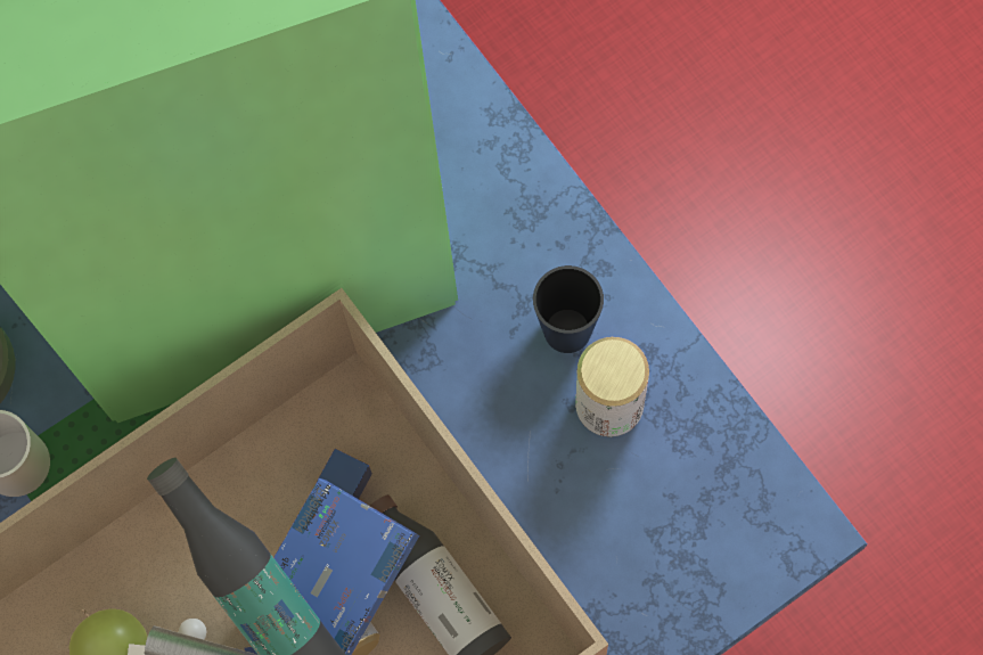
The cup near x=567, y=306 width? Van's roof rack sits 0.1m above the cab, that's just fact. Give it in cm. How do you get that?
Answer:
Depth: about 196.0 cm
Edges: (534, 309), (601, 309)
Apparent size = 601 - 534 = 67 px
Focal length: about 2050 px
True size = depth * apparent size / focal length = 196.0 * 67 / 2050 = 6.4 cm
